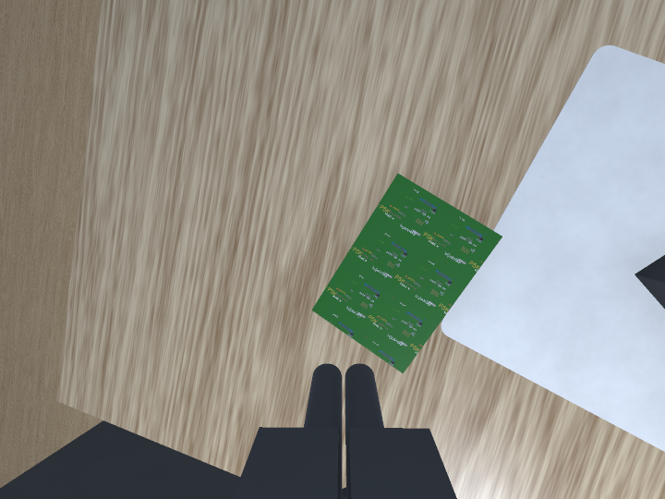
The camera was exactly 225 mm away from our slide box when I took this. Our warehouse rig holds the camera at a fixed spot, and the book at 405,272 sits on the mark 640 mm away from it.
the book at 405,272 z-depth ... 640 mm
